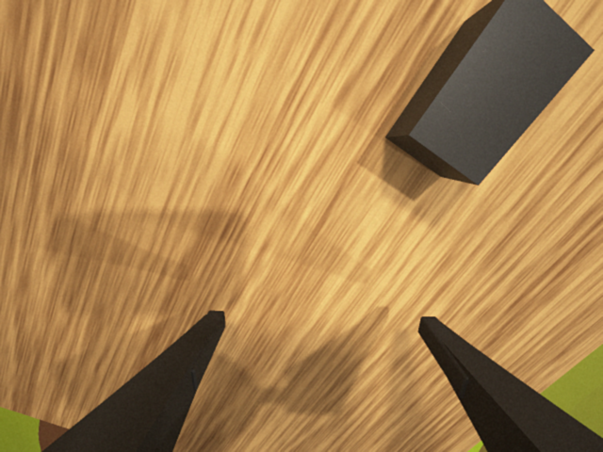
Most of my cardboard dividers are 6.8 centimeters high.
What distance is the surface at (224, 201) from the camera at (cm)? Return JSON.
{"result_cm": 11}
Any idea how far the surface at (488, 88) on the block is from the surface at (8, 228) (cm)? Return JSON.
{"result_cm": 21.1}
